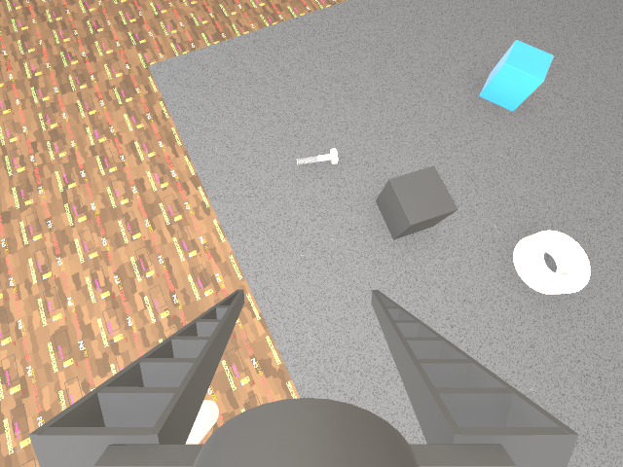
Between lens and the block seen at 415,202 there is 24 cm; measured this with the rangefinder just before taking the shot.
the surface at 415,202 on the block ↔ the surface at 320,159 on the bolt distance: 11 cm
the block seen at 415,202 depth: 24 cm
